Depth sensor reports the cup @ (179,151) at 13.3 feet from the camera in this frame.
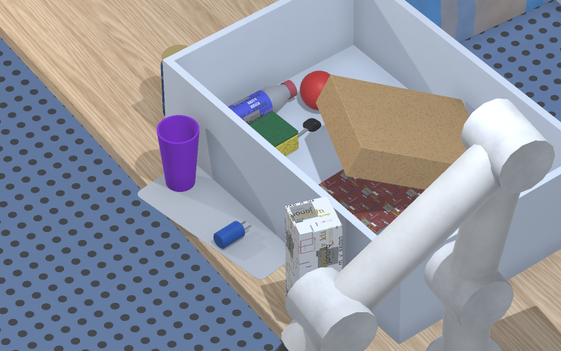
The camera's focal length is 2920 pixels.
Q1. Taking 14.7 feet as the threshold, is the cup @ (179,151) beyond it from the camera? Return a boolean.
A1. False

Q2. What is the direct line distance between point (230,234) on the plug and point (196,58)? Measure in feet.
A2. The segment joining point (230,234) on the plug and point (196,58) has a length of 0.9 feet.

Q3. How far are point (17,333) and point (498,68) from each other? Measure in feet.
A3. Measured point to point, point (17,333) and point (498,68) are 3.6 feet apart.

